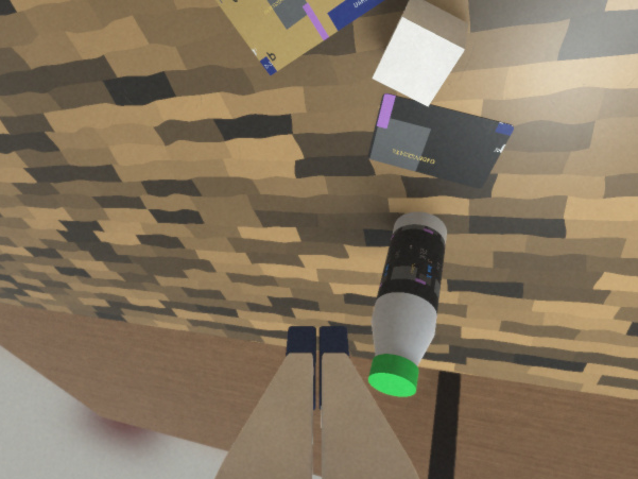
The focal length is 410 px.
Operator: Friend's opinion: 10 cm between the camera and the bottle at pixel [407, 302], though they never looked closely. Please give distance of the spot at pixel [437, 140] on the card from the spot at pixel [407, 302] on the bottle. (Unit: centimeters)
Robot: approx. 11 cm
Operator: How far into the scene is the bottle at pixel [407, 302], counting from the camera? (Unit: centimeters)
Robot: approx. 27 cm
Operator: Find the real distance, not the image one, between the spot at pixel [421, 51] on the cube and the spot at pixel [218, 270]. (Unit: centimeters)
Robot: approx. 35 cm
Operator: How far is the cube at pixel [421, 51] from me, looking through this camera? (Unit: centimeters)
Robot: approx. 21 cm
